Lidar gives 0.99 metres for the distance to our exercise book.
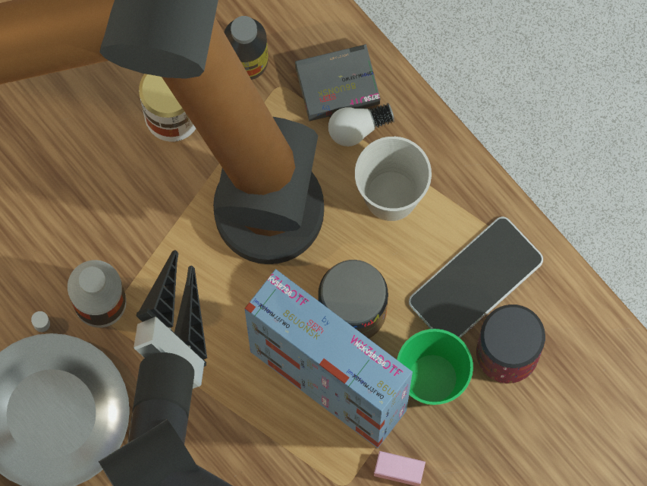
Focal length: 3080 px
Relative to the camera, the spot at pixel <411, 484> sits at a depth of 3.57 metres.
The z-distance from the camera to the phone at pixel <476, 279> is 3.62 metres.
